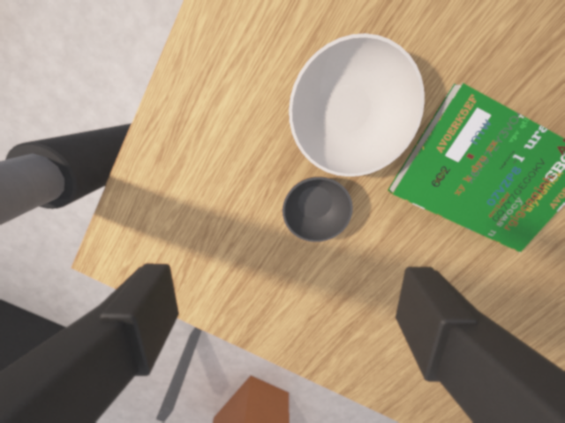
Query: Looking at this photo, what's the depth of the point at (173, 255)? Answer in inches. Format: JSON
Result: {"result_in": 16.8}
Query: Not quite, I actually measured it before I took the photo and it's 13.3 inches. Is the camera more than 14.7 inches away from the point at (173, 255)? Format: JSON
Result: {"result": false}
